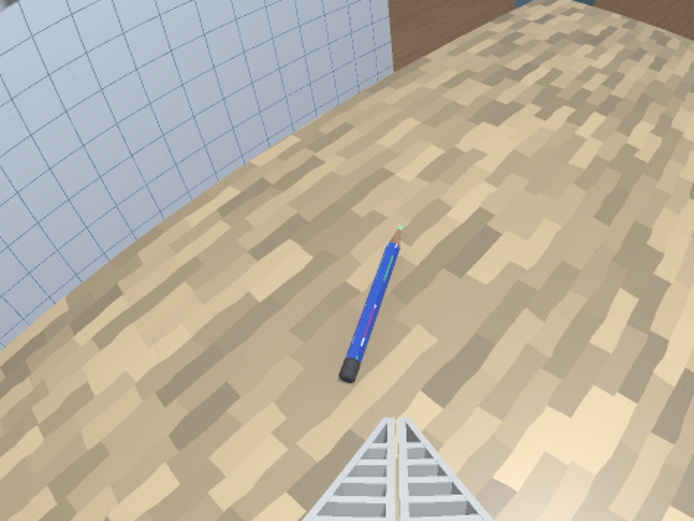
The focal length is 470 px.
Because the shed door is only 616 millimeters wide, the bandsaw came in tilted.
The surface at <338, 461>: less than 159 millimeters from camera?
No.

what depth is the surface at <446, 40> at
2380 millimeters.

